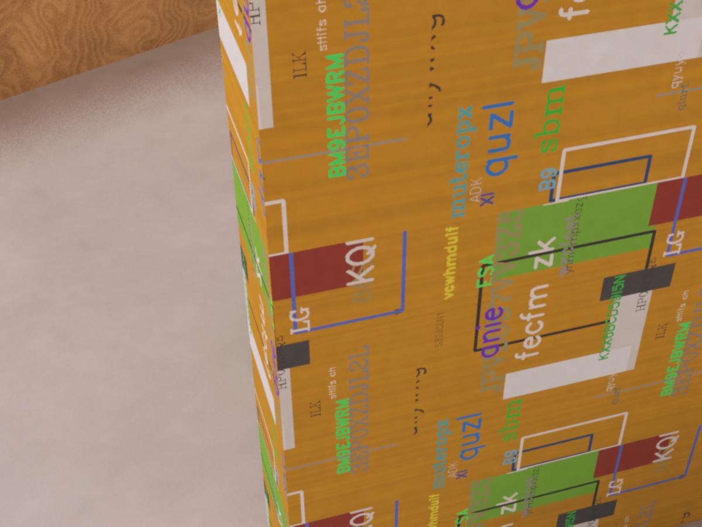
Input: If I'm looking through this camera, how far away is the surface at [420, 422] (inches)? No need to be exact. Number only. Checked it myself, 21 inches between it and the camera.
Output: 21
